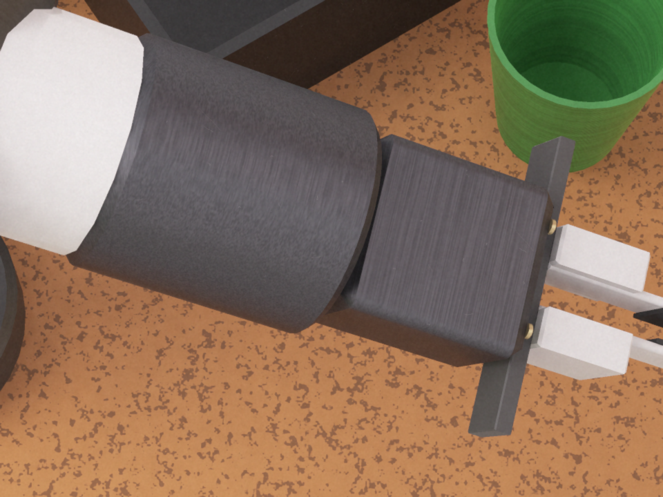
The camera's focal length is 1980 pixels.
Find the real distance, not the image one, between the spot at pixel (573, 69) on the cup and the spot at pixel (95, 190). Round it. Looks like 41 cm.
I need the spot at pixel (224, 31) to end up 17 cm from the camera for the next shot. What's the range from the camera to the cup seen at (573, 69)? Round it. Roughly 92 cm.
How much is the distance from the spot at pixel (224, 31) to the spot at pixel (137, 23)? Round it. Straight line: 8 cm.
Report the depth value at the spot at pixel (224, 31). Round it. Depth: 92 cm.
